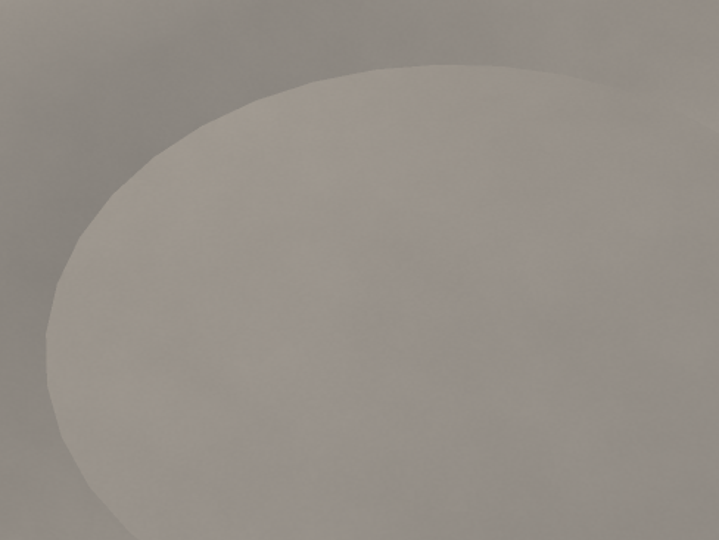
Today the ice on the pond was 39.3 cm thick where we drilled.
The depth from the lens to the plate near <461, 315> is 41.8 cm.
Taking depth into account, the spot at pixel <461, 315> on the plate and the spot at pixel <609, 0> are 8.7 cm apart.
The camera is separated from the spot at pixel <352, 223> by 43.6 cm.
